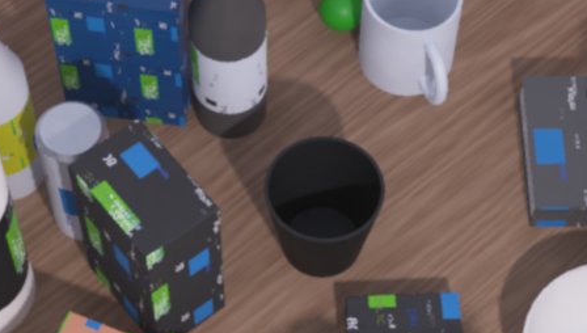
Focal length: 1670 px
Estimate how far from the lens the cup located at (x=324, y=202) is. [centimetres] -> 134.5 cm.
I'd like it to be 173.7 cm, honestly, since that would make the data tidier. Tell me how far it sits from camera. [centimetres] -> 134.5 cm.
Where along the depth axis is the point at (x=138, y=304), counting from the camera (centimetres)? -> 125.7 cm.
